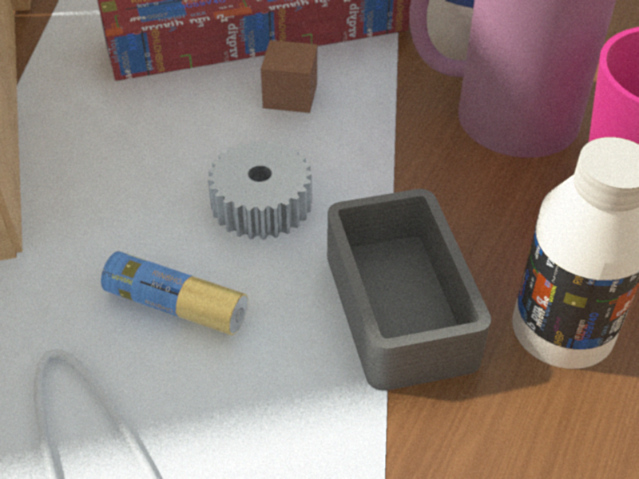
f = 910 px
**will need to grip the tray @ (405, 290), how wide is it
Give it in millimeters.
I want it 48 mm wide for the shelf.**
~63 mm

